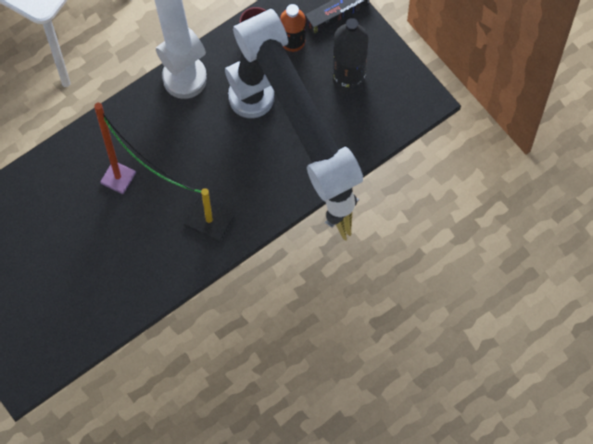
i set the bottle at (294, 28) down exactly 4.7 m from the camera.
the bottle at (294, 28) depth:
4.7 m.
